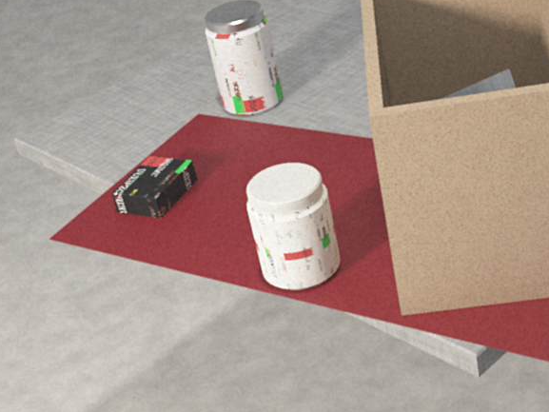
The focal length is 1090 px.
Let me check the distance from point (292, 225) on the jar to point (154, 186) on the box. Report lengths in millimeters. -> 278 mm.
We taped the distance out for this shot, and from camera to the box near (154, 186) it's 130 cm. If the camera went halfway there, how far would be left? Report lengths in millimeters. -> 650 mm.
